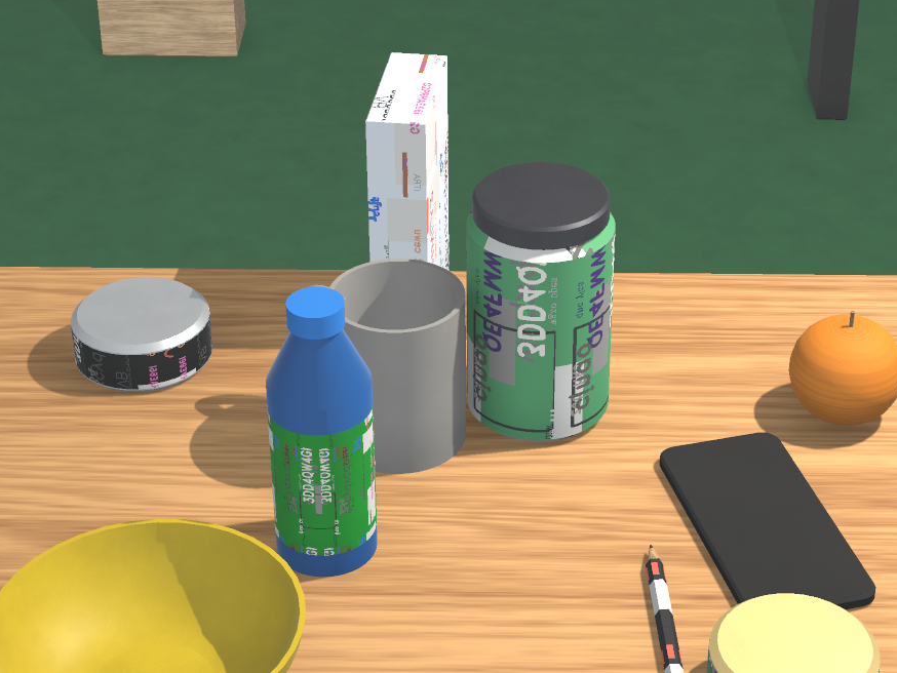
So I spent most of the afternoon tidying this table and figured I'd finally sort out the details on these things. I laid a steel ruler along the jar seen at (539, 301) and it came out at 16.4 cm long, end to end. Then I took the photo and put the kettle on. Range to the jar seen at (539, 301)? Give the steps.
True size = 16.4 cm (your figure)
Opposite edges: (540, 162), (540, 441)
Size in pixels = 441 - 162 = 279 px
Focal length ≈ 2090 px
Distance from the camera = focal length * true size / size in pixels = 2090 * 16.4 / 279 = 122.9 cm
